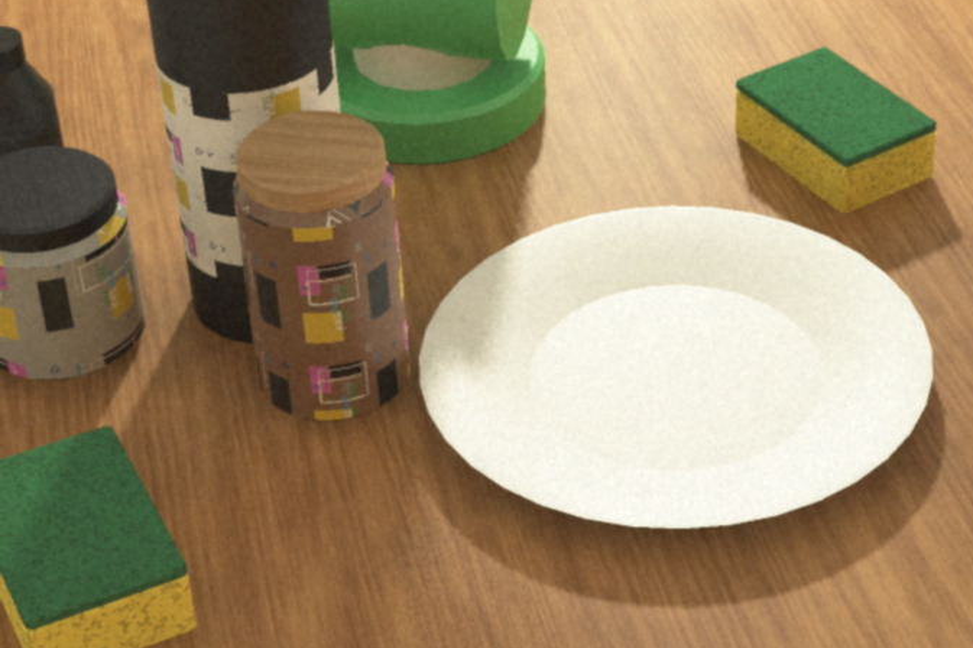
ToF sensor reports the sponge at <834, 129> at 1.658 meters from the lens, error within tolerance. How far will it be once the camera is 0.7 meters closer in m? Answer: 0.958 meters
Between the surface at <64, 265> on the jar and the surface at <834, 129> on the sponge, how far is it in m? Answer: roughly 0.54 meters
